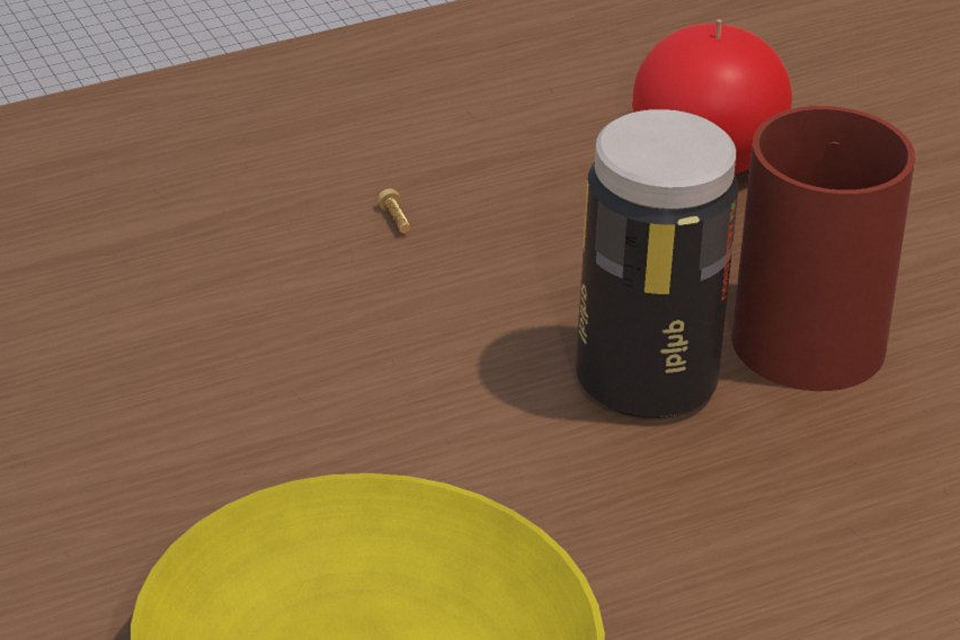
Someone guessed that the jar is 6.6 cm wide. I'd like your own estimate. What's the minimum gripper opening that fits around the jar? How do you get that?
Distance from the camera ≈ 112.0 cm
Edges: (583, 257), (729, 269)
Span in the image = √((729 − 583)² + (269 − 257)²) = 146 px
Focal length ≈ 2510 px
True span = distance from the camera × span in the image ÷ focal length = 112.0 × 146 ÷ 2510 = 6.5 cm
